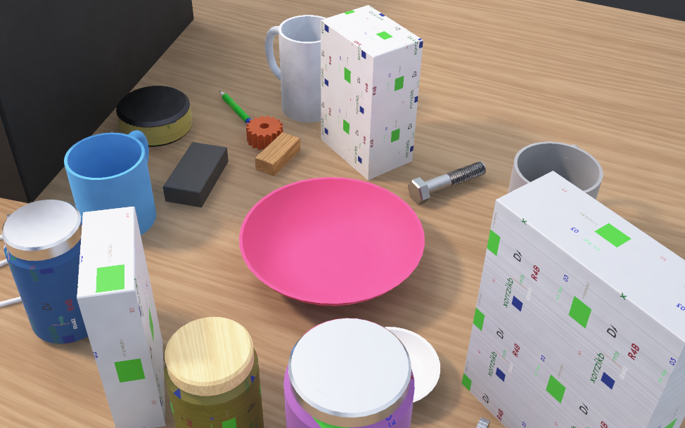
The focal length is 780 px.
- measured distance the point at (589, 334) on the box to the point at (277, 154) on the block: 0.458 meters
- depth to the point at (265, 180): 0.864 meters
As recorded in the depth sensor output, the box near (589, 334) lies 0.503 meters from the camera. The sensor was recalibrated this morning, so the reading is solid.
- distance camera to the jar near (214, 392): 0.535 meters
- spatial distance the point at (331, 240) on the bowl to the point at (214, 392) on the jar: 0.28 meters
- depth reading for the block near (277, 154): 0.872 meters
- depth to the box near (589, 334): 0.503 meters
